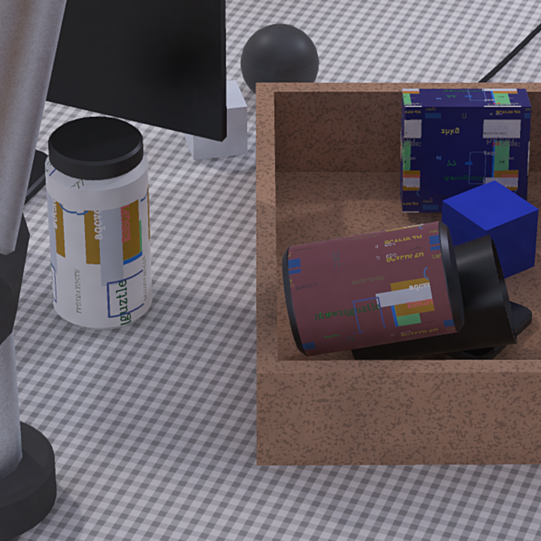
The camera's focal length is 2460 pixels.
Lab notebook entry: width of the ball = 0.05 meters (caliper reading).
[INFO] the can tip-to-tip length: 0.09 meters.
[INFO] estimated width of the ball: 0.05 meters.
